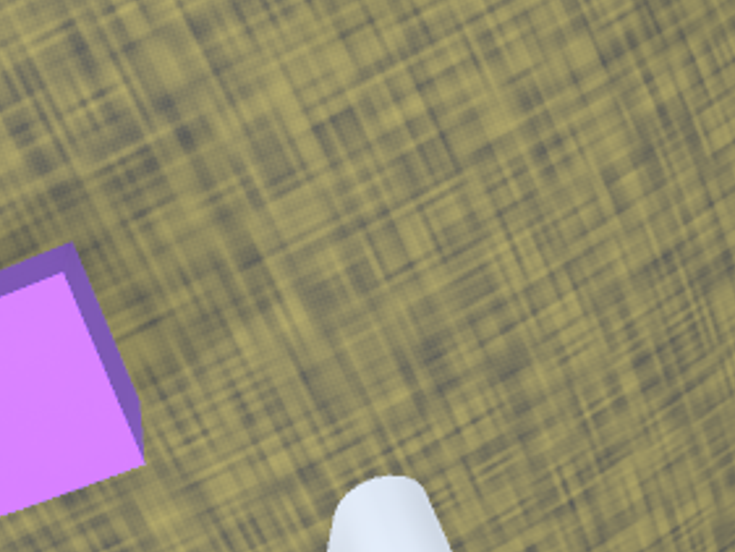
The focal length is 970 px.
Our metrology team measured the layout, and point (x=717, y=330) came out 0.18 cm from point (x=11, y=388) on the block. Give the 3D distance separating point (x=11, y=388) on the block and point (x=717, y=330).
That 0.18 cm doesn't fit this picture. I'd estimate 0.18 m.

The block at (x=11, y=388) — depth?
0.169 m

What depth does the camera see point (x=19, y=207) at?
0.201 m

